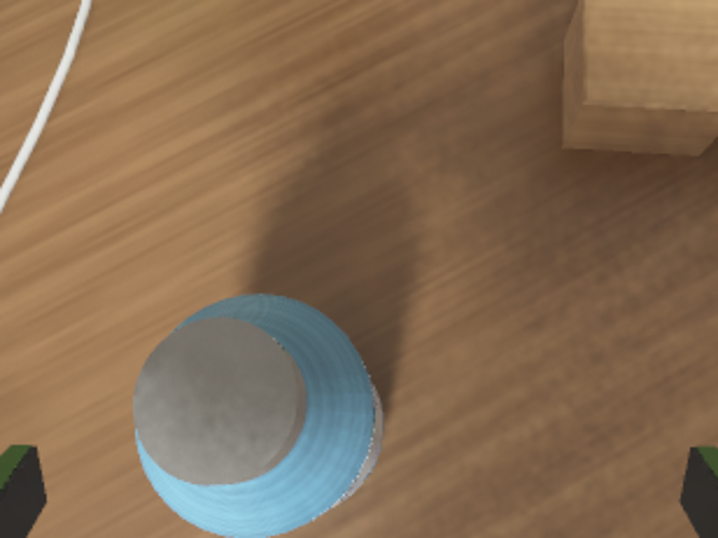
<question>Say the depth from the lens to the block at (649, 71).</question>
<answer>231 mm.</answer>
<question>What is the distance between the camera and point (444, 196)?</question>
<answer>263 mm.</answer>
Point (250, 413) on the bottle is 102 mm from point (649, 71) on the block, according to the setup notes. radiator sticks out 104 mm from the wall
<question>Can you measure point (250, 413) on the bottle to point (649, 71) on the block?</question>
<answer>102 mm.</answer>
